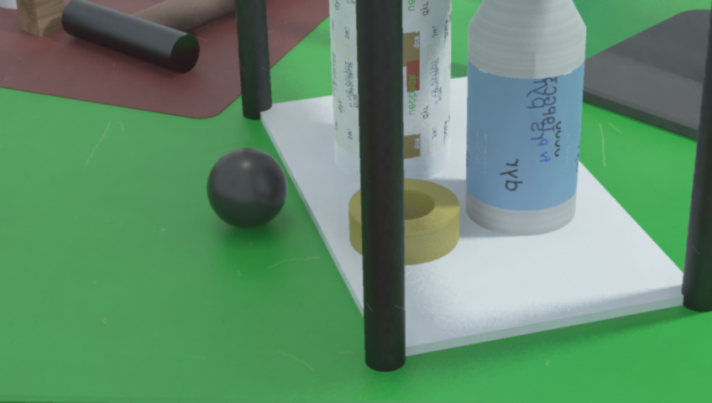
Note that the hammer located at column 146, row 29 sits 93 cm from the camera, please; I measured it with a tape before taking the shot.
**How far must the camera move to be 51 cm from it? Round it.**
42 cm

